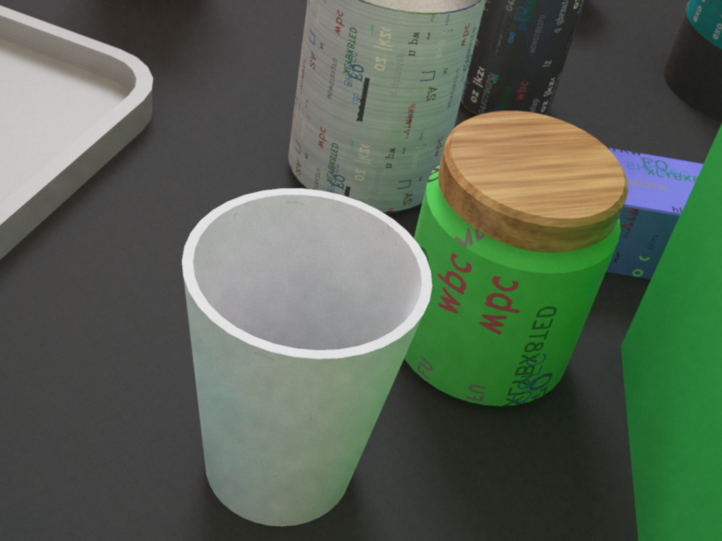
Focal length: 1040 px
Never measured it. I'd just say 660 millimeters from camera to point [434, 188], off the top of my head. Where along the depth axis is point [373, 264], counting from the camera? 335 millimeters
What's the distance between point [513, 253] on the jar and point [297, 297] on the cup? 74 millimeters
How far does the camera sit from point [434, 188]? 371 millimeters
